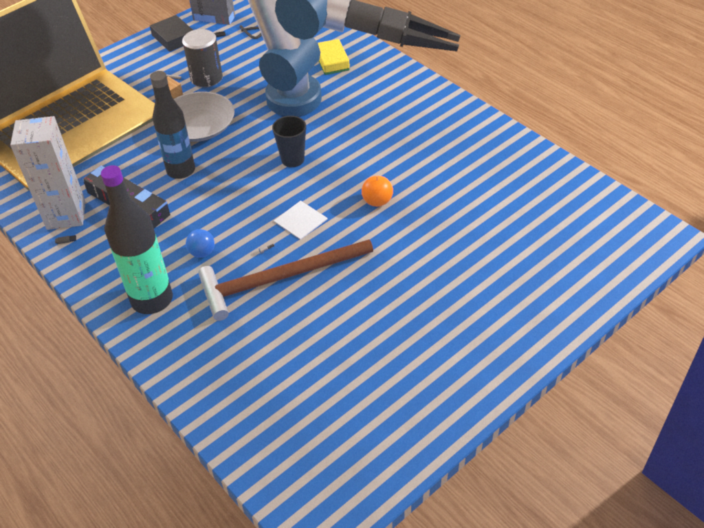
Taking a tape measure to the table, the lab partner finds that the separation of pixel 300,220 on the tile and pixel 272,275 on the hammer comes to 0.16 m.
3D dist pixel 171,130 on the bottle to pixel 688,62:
2.16 m
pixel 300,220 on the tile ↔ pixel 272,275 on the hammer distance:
0.16 m
